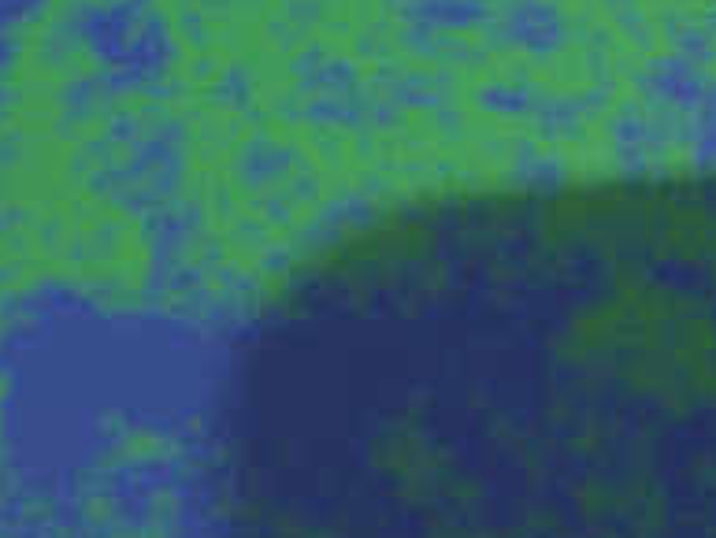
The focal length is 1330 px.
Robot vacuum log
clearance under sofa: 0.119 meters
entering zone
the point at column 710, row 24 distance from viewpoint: 0.244 meters.
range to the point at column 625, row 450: 0.211 meters.
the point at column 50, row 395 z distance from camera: 0.212 meters.
